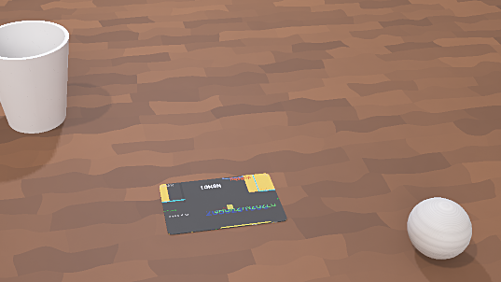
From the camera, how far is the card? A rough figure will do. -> It's about 18 in away.
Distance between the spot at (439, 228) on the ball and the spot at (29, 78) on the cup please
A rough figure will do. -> Close to 13 in.
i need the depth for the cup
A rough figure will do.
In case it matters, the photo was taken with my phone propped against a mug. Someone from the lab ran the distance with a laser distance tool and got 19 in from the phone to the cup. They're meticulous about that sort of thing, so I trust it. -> 19 in, going by the figure you gave.
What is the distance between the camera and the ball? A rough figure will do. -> It's 15 in away.
